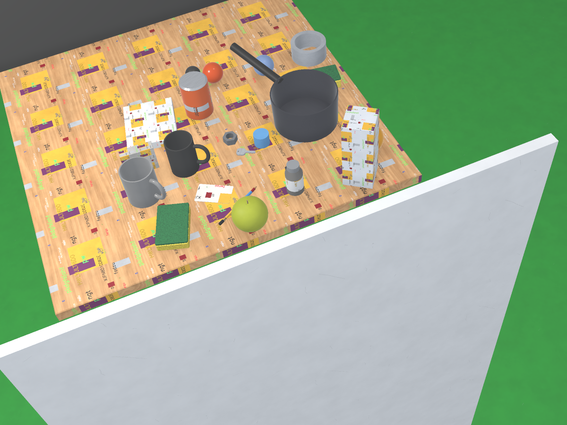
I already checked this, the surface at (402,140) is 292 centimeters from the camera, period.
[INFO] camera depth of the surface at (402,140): 292 centimeters
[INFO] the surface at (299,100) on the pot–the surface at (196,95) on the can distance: 27 centimeters
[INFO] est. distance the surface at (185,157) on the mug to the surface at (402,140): 142 centimeters
